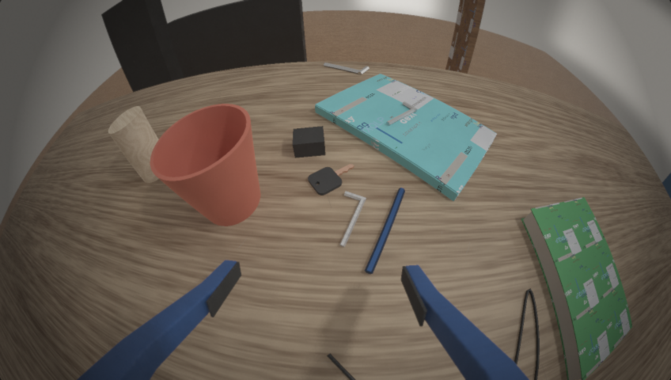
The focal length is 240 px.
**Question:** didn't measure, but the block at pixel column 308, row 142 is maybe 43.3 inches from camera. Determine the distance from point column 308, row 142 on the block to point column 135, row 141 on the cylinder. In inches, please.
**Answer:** 7.3 inches.

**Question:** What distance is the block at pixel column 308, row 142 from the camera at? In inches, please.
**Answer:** 8.9 inches.

